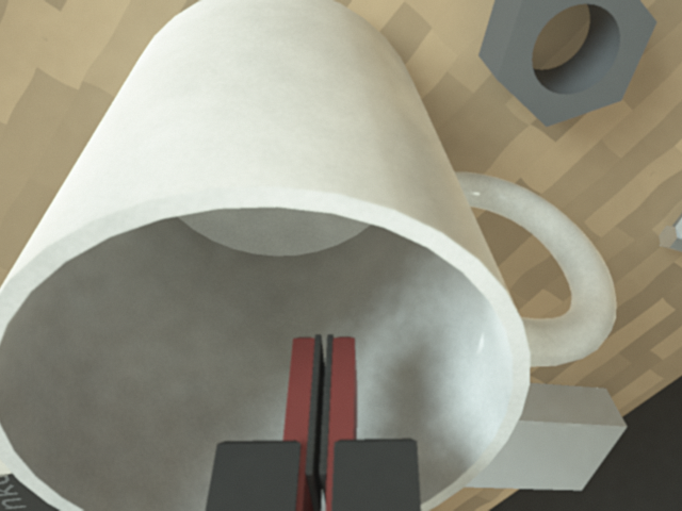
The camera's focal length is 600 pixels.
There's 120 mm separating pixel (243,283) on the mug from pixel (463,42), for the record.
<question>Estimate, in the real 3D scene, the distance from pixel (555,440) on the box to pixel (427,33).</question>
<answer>216 mm</answer>
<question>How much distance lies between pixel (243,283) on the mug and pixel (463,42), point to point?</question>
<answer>120 mm</answer>
